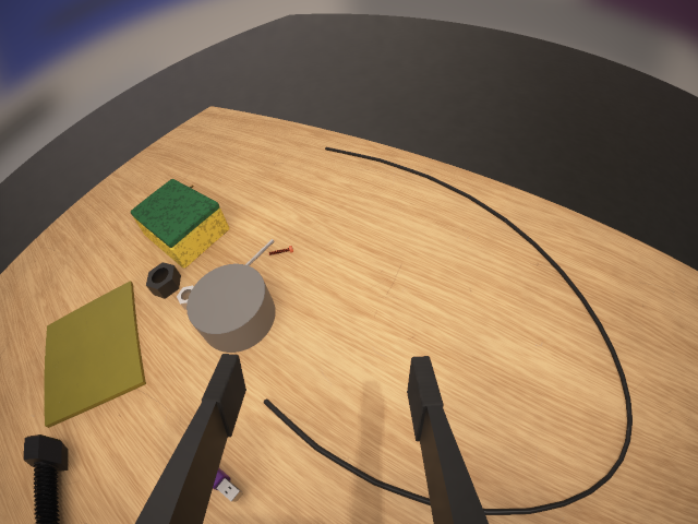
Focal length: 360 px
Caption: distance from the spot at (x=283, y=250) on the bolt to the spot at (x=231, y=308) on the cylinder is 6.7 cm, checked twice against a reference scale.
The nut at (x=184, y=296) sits 23.6 cm from the camera.
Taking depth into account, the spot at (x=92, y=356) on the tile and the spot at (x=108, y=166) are 232.6 cm apart.
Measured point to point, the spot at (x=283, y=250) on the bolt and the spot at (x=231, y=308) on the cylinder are 6.7 cm apart.
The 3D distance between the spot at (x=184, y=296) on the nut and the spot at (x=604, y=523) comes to 29 cm.
